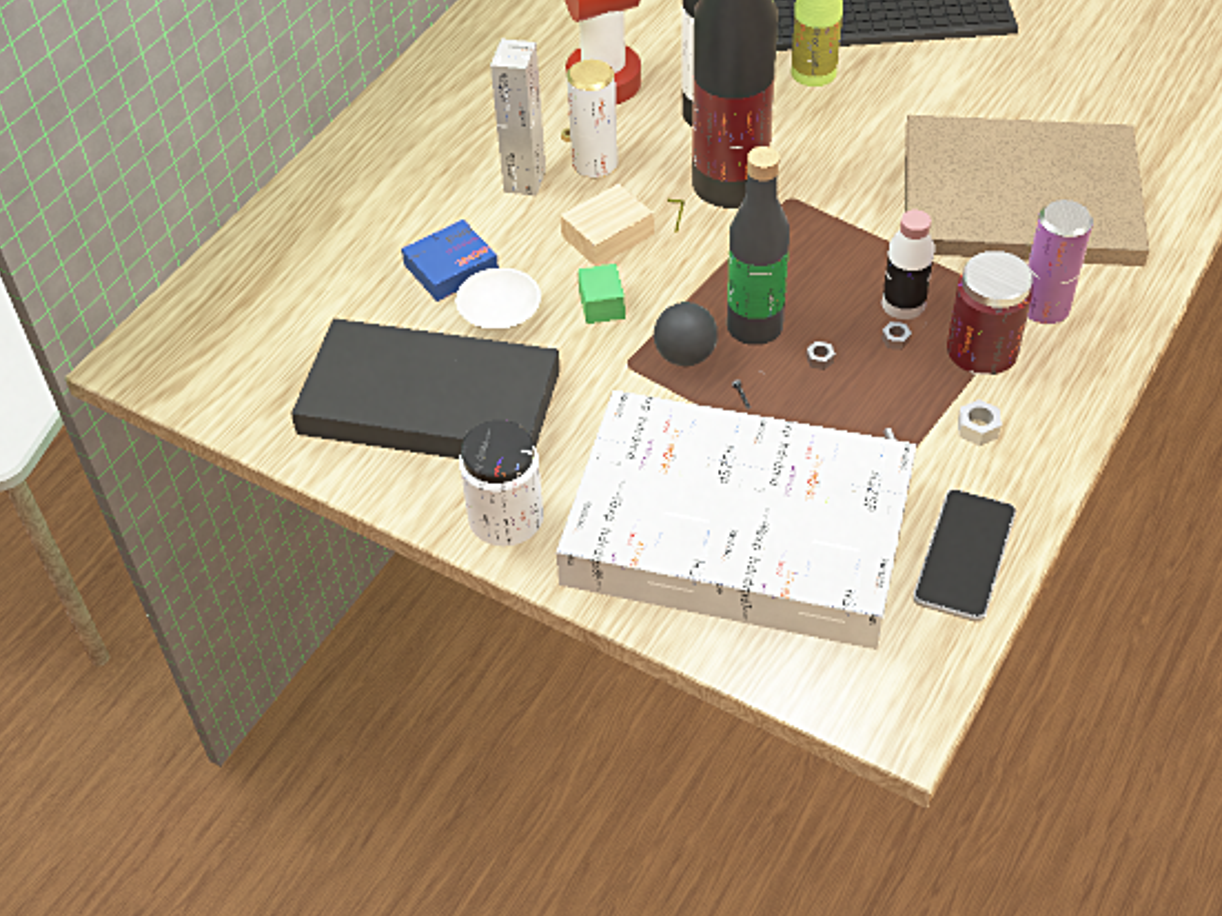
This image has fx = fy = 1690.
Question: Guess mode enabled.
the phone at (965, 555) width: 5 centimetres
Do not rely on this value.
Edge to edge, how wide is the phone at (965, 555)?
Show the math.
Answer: Depth ≈ 158.6 cm
Opposite edges: (930, 544), (998, 564)
Apparent span = √((998 - 930)² + (564 - 544)²) = 71 px
Physical span = depth × apparent span / focal length = 158.6 × 71 / 1690 = 6.7 cm
